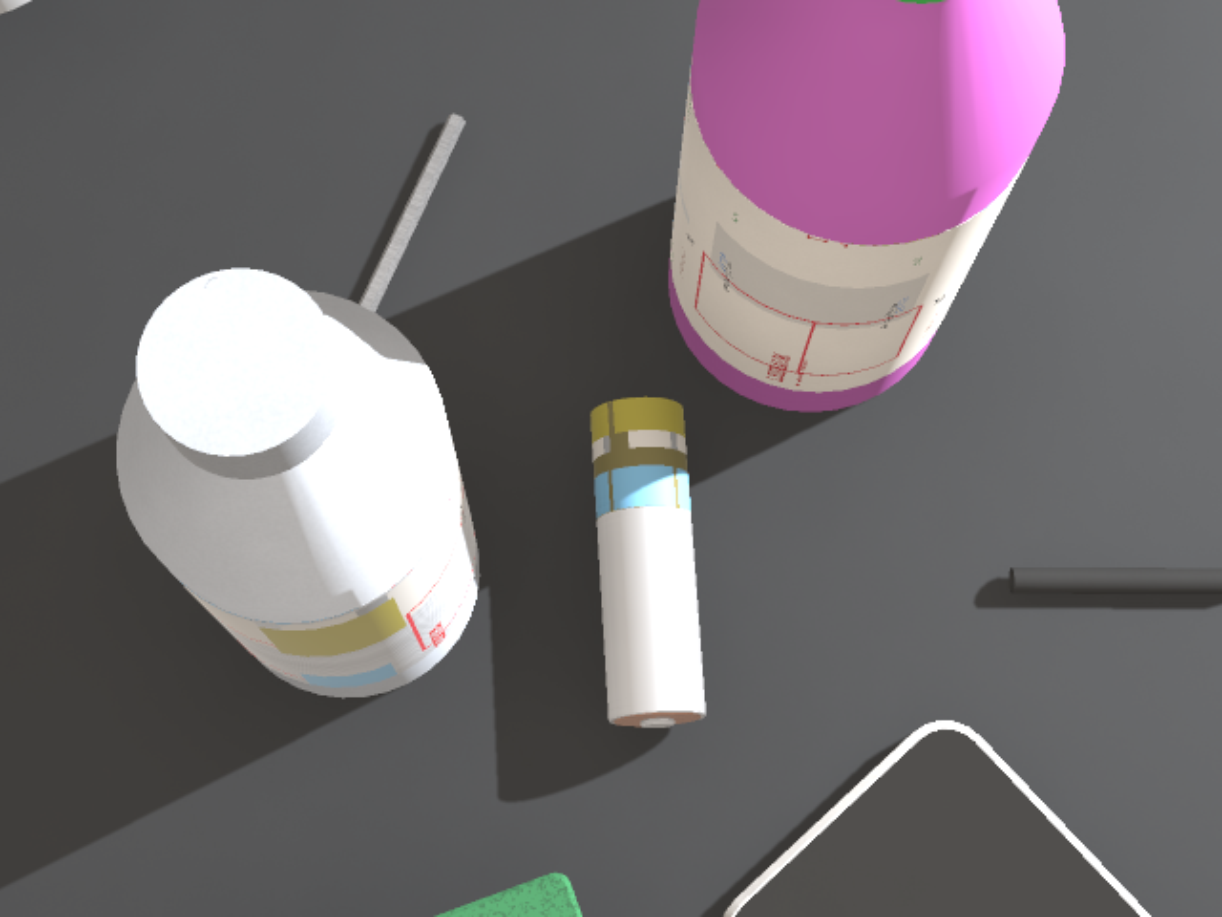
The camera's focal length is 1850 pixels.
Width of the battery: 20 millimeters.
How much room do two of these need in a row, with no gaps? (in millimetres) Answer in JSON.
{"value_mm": 40}
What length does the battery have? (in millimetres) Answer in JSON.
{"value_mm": 71}
